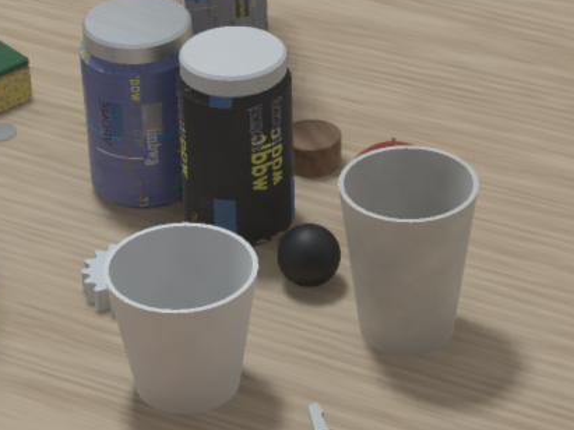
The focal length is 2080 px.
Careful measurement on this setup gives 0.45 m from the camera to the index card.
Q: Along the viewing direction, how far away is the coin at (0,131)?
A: 1.458 m
